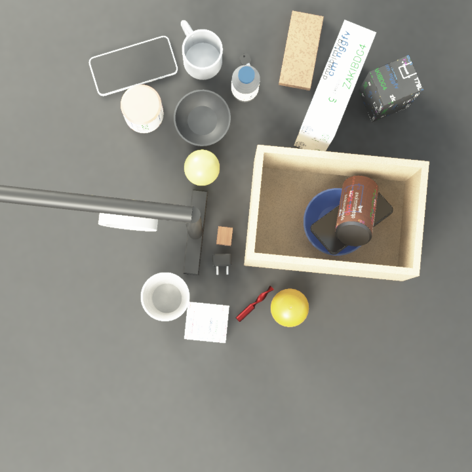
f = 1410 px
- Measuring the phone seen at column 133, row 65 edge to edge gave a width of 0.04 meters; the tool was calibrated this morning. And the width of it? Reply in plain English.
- In reality, the phone seen at column 133, row 65 is 0.04 meters wide.
